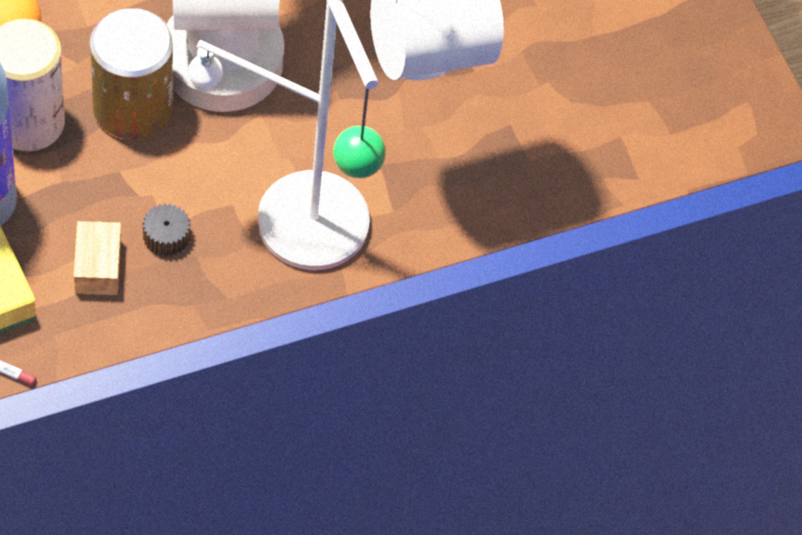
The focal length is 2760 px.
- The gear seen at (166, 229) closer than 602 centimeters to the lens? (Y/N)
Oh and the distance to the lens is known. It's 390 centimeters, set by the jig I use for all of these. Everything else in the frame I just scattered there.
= Y
